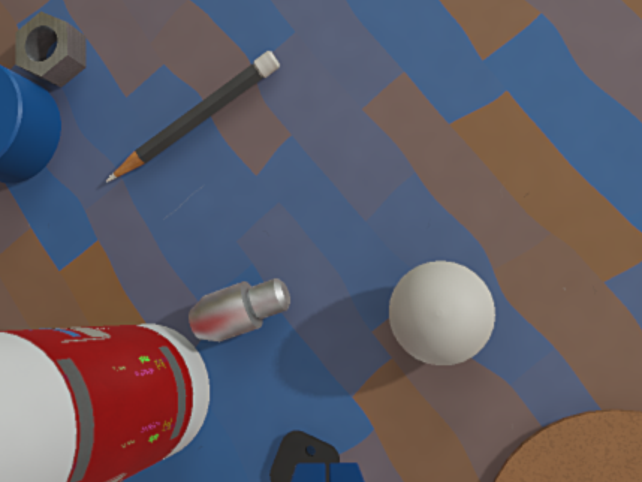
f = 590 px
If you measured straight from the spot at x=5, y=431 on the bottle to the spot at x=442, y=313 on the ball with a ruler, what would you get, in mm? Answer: approx 122 mm
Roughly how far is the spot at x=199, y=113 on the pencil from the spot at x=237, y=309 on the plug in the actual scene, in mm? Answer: Around 83 mm, point to point.
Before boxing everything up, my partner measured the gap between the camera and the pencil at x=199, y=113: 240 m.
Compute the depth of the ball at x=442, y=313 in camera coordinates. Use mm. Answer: Estimated at 183 mm.
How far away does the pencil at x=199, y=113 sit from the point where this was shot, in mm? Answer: It looks closer to 240 mm, so I'd double-check that 240 m.
